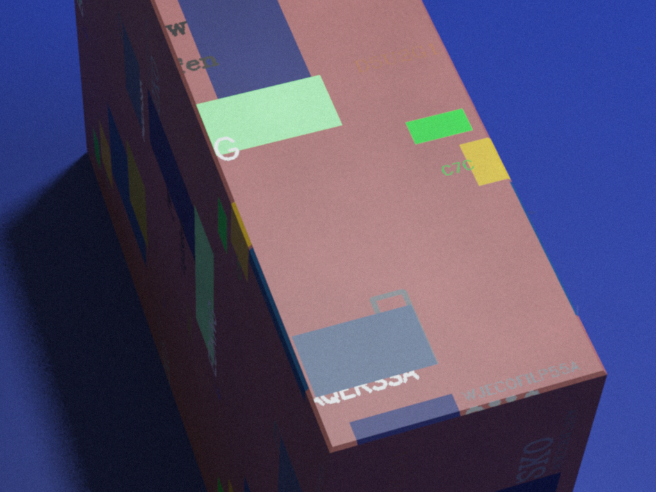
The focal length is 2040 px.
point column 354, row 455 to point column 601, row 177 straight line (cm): 28
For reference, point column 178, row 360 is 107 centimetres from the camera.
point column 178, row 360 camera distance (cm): 107
